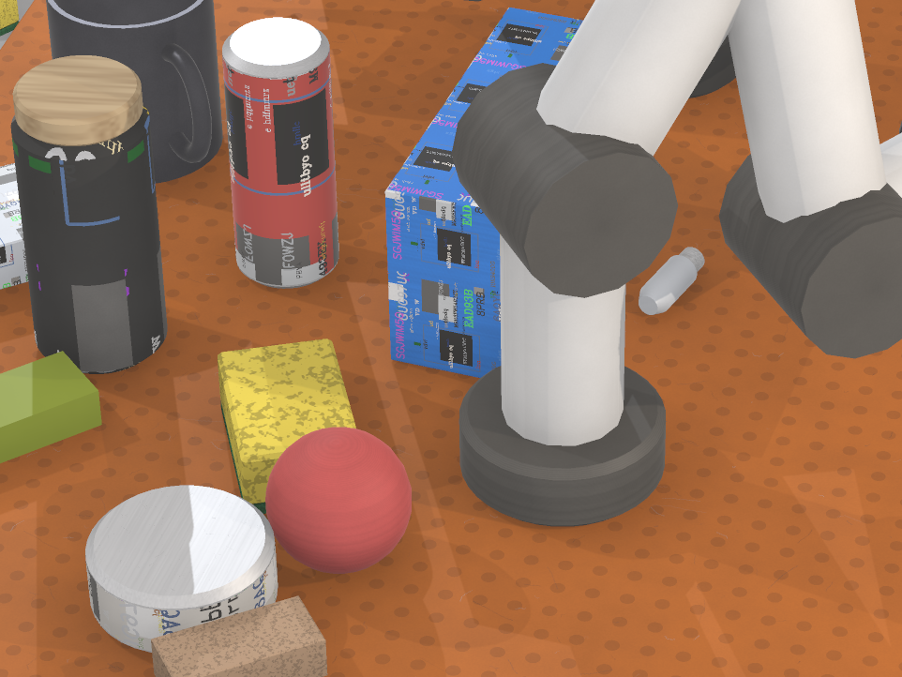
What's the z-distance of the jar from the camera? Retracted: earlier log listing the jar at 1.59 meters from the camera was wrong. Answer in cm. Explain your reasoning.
Physical span ~ 15.9 cm
Opposite edges: (73, 55), (105, 373)
Span in pixels = sqrt((105 - 73)**2 + (373 - 55)**2) = 320 px
Focal length ~ 3350 px
Distance = focal length * physical span / span in pixels = 3350 * 15.9 / 320 = 166.5 cm
